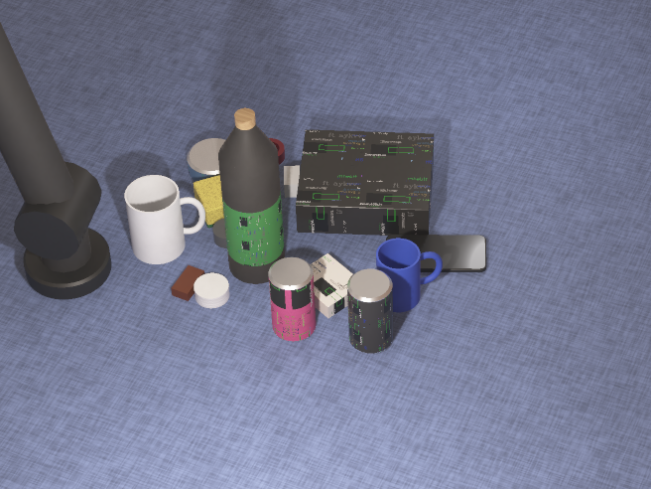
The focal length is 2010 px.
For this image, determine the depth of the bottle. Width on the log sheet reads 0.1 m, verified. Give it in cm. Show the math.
True span = 10.0 cm (given)
Endpoints: (222, 199), (280, 193)
Span in pixels = sqrt((280 - 222)**2 + (199 - 193)**2) = 58 px
Distance from the camera = focal length * true span / span in pixels = 2010 * 10.0 / 58 = 346.6 cm
